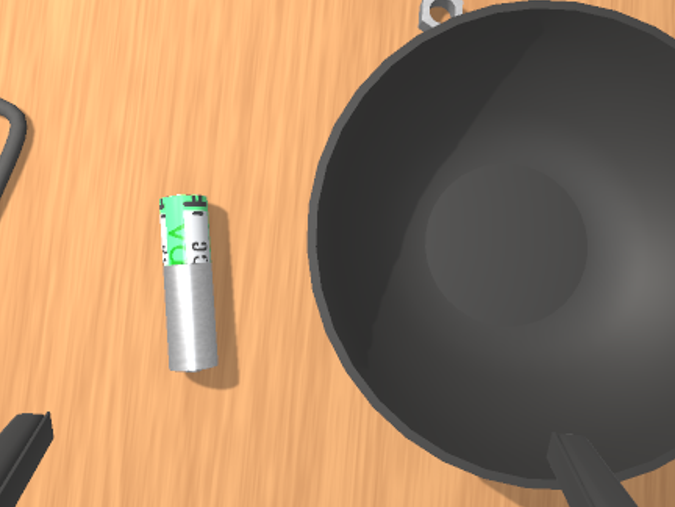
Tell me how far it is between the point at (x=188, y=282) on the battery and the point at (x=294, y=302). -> The point at (x=188, y=282) on the battery and the point at (x=294, y=302) are 4.4 centimetres apart.
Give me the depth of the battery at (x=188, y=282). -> In camera coordinates, the battery at (x=188, y=282) has a depth of 23 centimetres.
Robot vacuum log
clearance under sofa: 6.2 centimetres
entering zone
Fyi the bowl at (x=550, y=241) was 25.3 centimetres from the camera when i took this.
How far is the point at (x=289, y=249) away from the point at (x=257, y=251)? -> As the crow flies, the point at (x=289, y=249) to the point at (x=257, y=251) is 1.3 centimetres.
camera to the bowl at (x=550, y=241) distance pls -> The bowl at (x=550, y=241) sits 25.3 centimetres from the camera.
